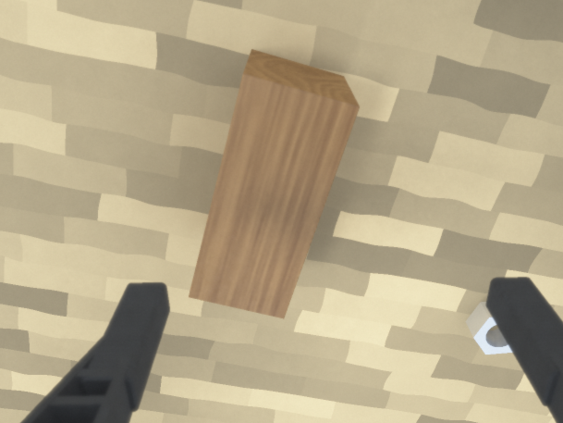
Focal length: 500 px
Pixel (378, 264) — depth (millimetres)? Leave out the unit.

263

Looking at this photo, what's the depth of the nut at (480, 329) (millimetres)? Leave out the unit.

266

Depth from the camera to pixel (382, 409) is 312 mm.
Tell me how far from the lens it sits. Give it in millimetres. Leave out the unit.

312

